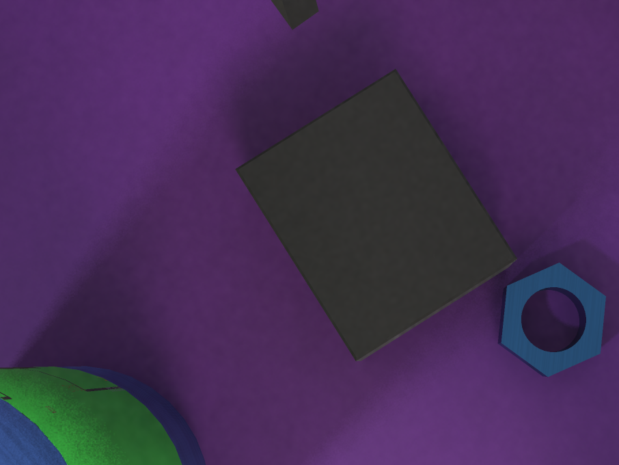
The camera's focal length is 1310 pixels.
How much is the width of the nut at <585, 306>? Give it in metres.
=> approx. 0.037 m
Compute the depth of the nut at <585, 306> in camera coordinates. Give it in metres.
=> approx. 0.421 m
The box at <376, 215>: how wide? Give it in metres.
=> approx. 0.058 m
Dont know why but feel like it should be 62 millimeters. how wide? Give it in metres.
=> approx. 0.058 m
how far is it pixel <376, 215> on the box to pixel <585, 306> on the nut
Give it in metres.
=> approx. 0.076 m
